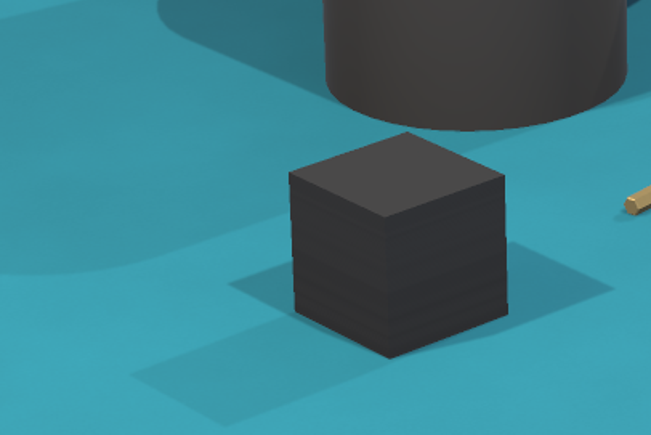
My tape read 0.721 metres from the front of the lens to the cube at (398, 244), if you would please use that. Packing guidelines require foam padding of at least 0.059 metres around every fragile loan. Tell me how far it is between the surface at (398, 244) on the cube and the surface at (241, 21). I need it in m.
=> around 0.154 metres
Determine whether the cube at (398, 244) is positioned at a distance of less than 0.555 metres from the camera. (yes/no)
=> no
